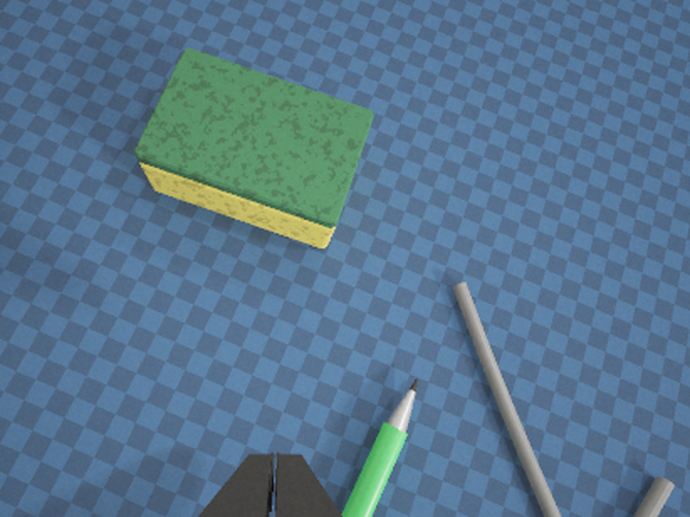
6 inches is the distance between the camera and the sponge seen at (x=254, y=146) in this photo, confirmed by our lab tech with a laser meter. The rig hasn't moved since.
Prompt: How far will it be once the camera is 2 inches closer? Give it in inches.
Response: Going by the figure you gave, it's 4 inches.

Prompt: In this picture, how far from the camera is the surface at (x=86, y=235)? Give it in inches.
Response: Relative to the camera, the surface at (x=86, y=235) sits at a depth of 6 inches.

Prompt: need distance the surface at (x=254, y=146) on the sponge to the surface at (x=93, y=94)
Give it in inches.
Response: Between the surface at (x=254, y=146) on the sponge and the surface at (x=93, y=94), the distance is 4 inches.

